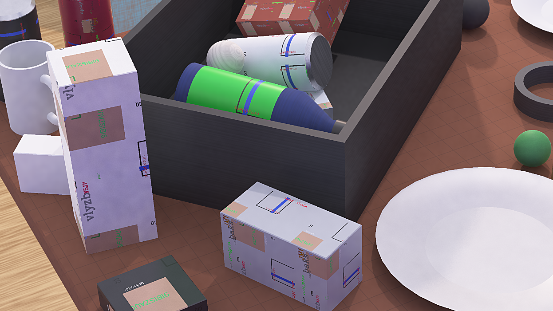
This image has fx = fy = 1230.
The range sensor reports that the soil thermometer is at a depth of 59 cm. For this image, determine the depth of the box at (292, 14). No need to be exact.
About 143 cm
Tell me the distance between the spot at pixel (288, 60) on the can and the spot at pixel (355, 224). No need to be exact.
About 29 cm
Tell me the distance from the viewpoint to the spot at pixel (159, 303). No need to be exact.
About 113 cm
